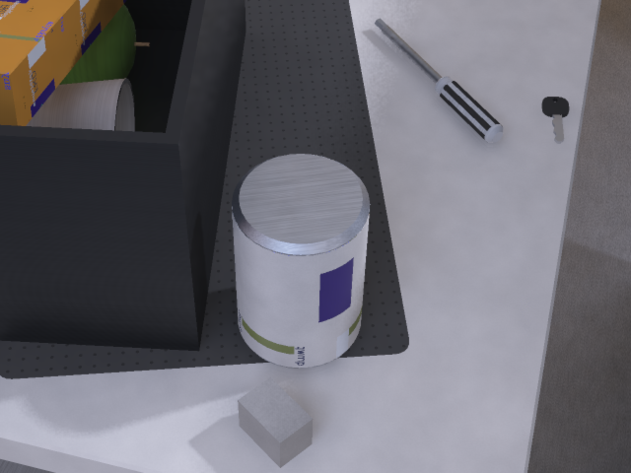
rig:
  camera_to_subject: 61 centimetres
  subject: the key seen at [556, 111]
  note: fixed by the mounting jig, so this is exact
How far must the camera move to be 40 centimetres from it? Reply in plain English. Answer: Going by the figure you gave, it's 21 centimetres.
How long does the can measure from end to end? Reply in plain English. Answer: 9.3 centimetres end to end.
